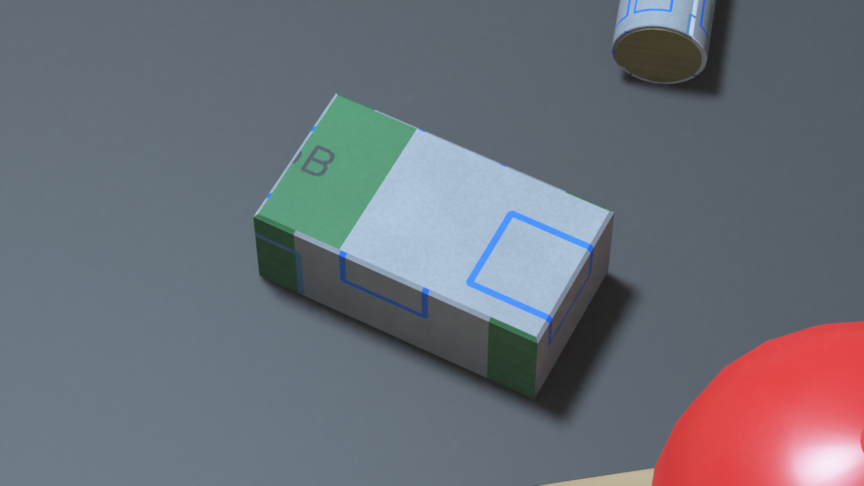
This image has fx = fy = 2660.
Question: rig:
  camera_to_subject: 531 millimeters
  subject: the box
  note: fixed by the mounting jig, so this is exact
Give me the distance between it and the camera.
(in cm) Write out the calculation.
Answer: Depth: about 53.1 cm (given)
Answer: 53.1 cm
